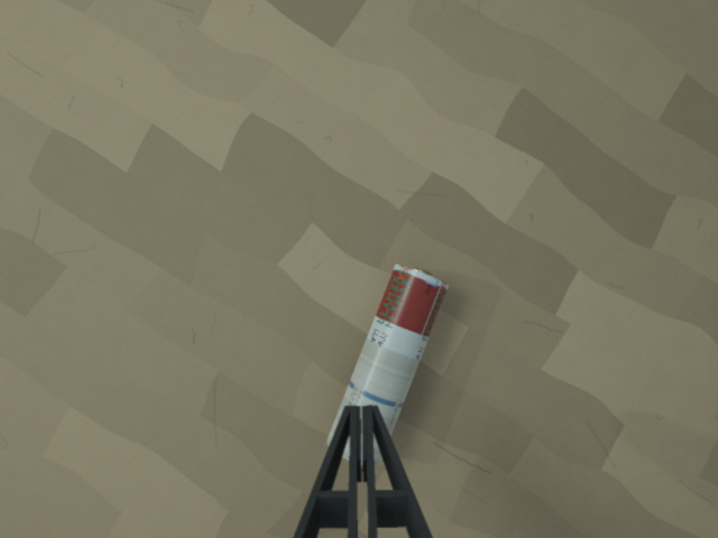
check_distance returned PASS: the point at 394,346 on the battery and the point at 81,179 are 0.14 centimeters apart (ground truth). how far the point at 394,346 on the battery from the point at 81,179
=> Roughly 13.7 centimeters. The 0.14 centimeters figure must have the wrong number or unit.
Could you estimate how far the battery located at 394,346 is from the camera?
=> 16.6 centimeters
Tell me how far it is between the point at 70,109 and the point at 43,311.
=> 7.9 centimeters
